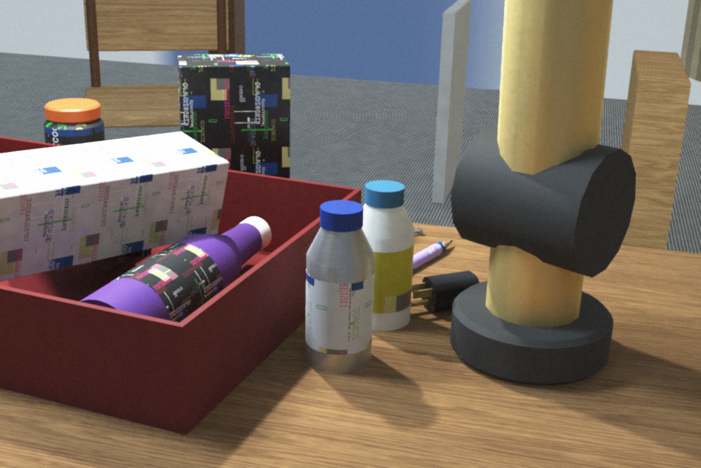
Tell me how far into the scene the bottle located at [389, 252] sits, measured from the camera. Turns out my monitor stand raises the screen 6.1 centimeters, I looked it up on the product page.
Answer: 72.8 centimeters
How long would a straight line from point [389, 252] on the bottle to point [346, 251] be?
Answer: 7.7 centimeters
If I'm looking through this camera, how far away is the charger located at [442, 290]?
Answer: 77.2 centimeters
